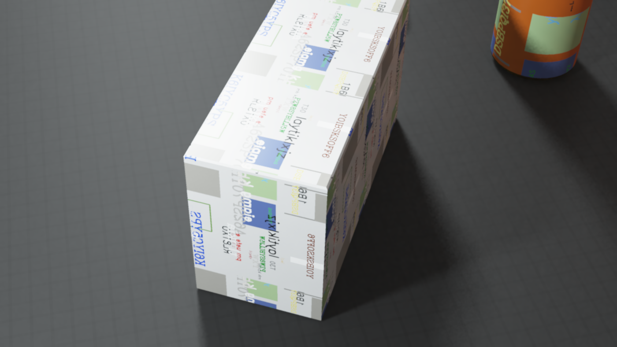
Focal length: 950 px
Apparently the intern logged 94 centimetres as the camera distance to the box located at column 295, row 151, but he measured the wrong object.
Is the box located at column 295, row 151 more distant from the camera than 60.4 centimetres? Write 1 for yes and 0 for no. 0
